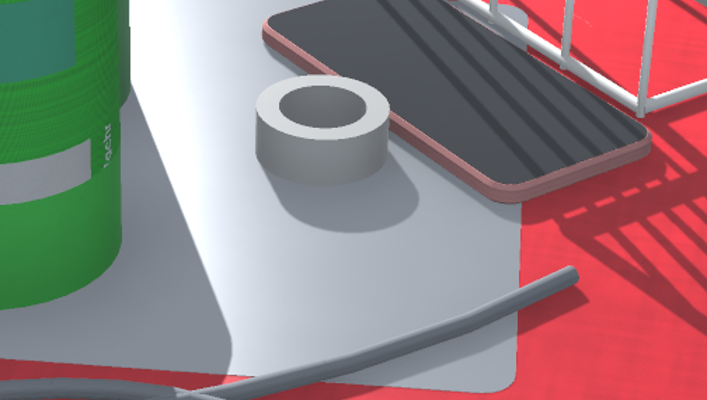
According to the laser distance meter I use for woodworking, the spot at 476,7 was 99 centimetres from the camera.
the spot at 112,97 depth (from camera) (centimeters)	79
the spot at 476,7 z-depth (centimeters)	99
